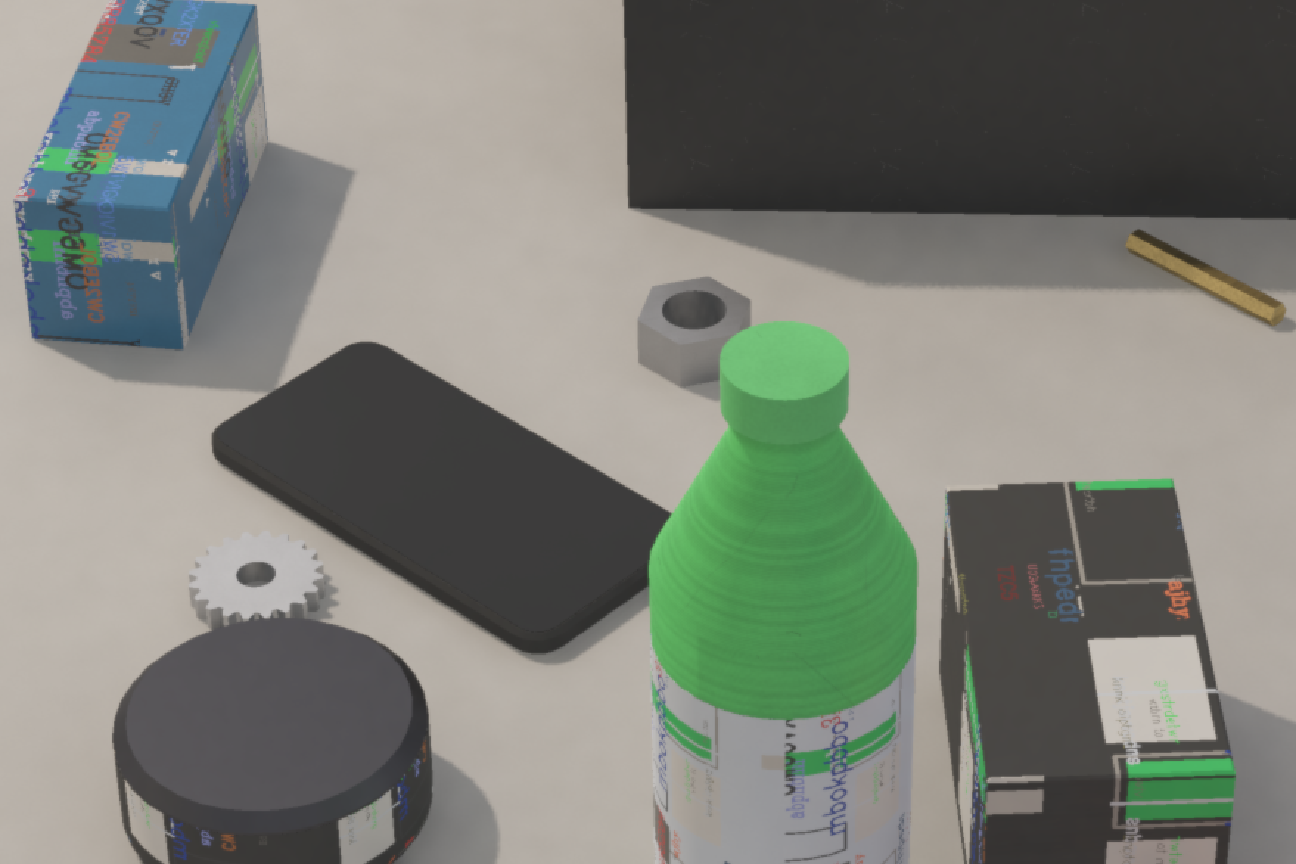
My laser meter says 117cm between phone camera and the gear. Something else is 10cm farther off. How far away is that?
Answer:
That would be 127cm.
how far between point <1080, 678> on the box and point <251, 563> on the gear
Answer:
Straight line: 27cm.
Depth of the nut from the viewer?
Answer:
It's 124cm away.
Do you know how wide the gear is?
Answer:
4cm wide.
